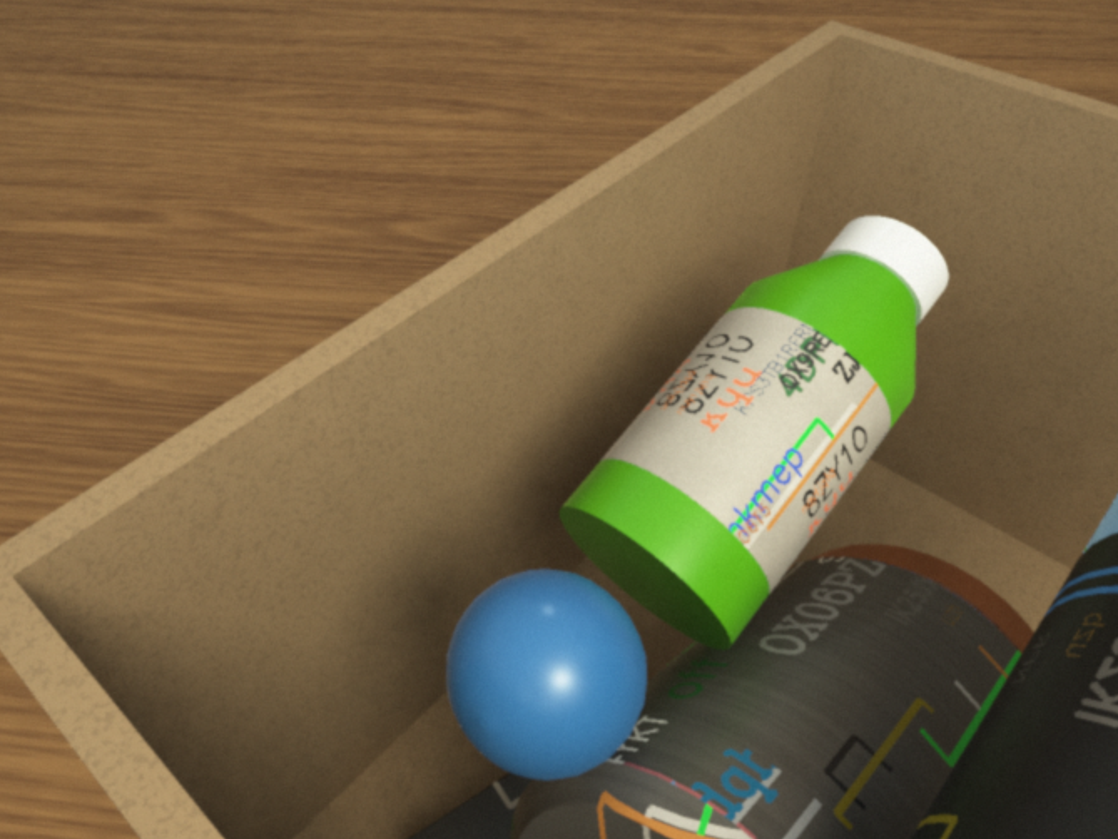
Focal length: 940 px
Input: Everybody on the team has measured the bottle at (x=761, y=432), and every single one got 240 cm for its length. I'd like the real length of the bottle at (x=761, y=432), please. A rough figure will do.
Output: 240 cm can't be right. It looks like about 12 cm.
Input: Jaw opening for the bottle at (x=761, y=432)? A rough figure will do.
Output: 5 cm.
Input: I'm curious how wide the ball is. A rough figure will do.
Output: 4 cm.
